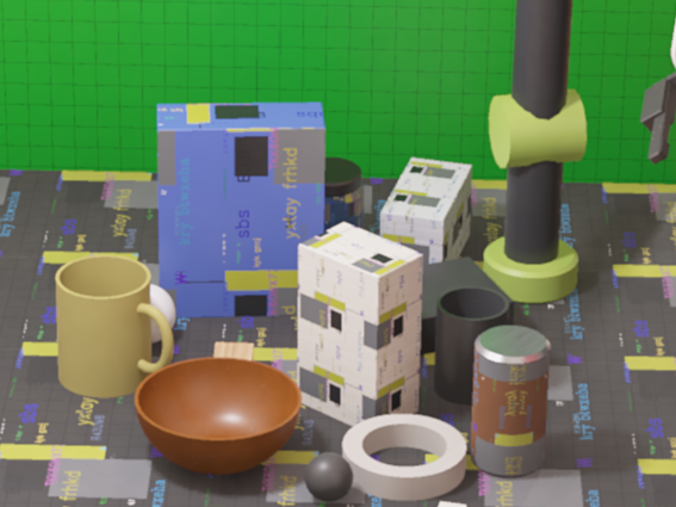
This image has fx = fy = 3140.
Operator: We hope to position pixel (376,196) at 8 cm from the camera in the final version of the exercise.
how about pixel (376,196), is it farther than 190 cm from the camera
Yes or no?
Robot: yes
